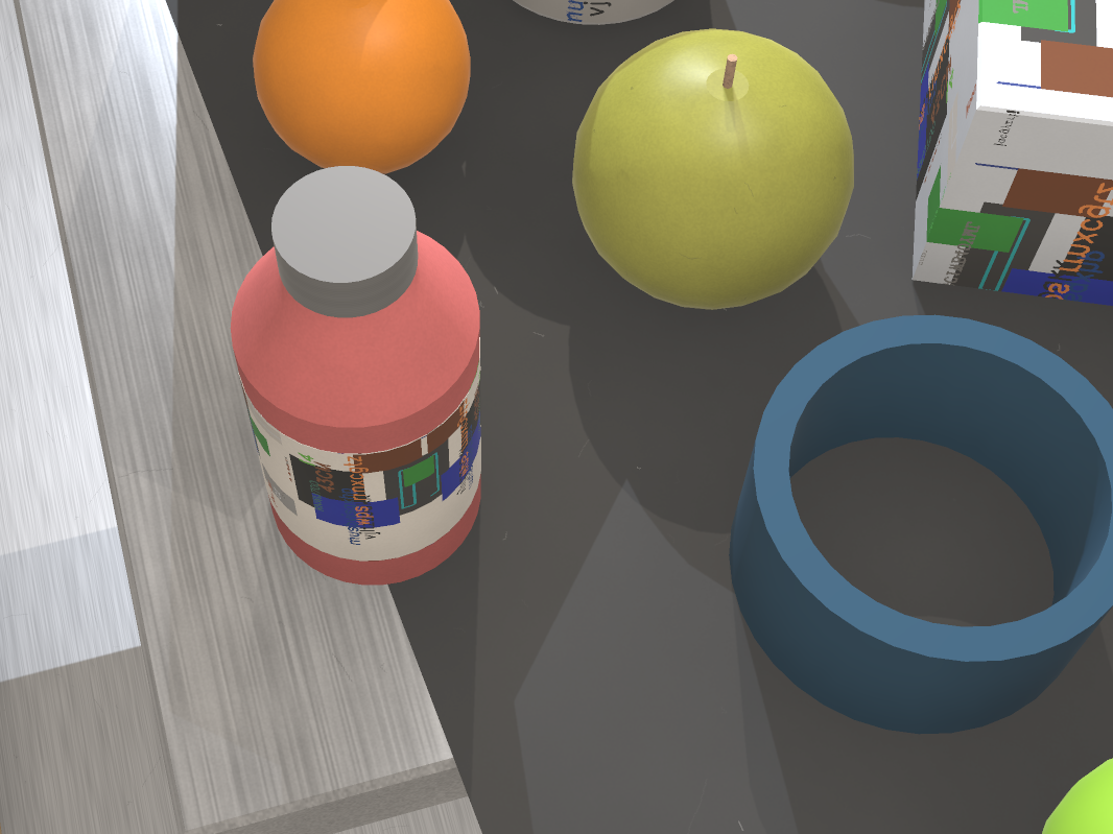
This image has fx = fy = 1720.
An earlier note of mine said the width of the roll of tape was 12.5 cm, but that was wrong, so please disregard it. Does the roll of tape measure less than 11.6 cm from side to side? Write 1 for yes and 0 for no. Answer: 1
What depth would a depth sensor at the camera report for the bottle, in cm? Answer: around 37 cm
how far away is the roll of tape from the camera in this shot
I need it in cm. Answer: around 45 cm
